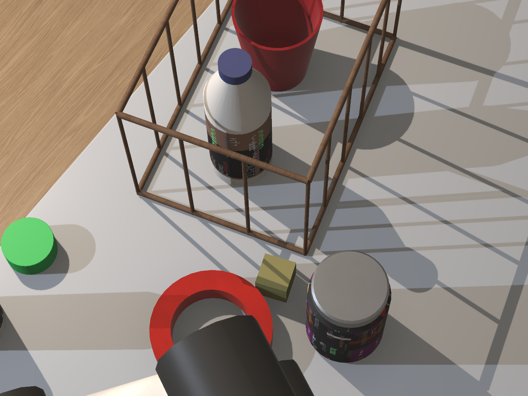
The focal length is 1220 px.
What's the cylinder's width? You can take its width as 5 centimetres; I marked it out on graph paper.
5 centimetres.
